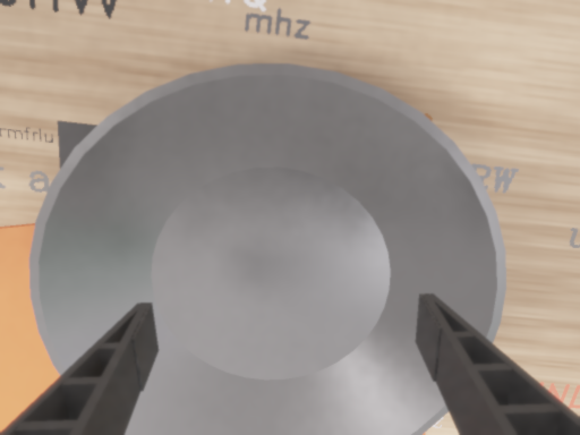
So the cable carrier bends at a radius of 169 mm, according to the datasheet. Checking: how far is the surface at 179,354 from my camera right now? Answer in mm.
183
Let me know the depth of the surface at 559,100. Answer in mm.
159
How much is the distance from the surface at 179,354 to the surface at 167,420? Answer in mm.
25
